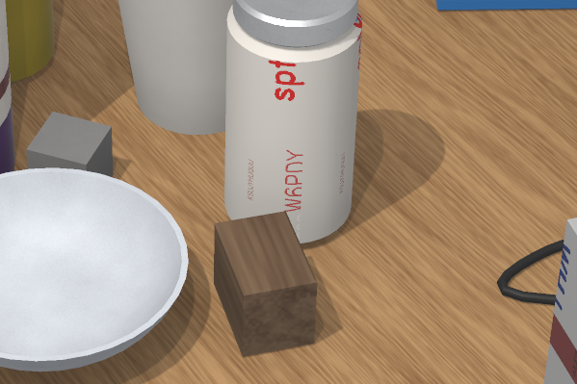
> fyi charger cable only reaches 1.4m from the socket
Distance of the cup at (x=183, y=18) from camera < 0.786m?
no
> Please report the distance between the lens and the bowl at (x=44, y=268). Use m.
1.111m
